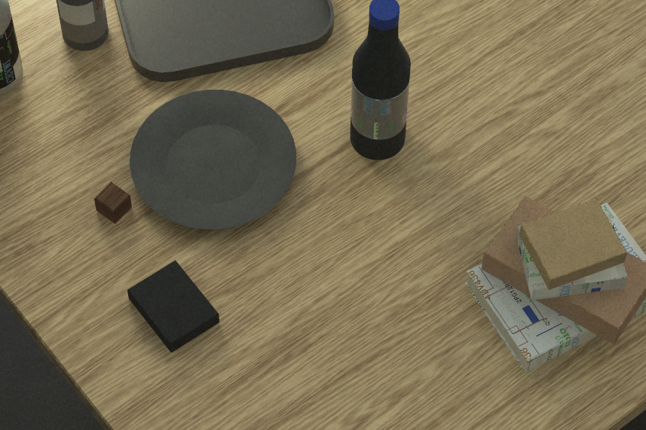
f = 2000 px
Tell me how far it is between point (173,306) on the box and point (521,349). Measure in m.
about 0.36m
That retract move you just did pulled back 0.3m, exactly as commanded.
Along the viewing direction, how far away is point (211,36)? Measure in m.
about 2.24m
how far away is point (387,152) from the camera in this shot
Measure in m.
about 2.14m
